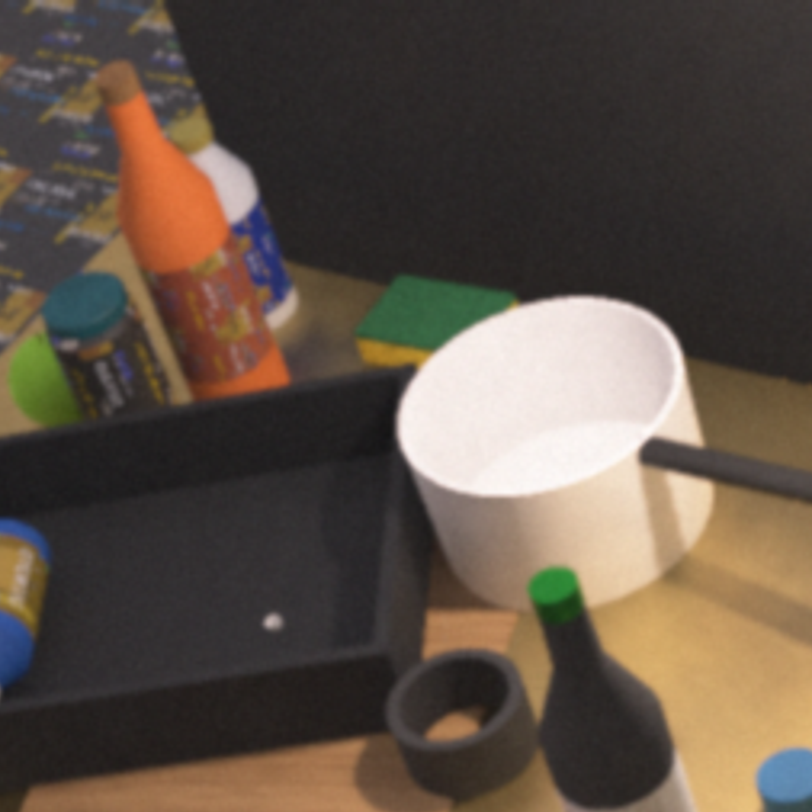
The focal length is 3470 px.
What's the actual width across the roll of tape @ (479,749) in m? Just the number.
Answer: 0.09
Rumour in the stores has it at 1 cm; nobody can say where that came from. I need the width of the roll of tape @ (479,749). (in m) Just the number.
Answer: 0.09
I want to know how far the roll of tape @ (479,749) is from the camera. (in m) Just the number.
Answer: 2.27
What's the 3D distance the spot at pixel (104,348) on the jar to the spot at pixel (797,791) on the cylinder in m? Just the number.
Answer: 0.69
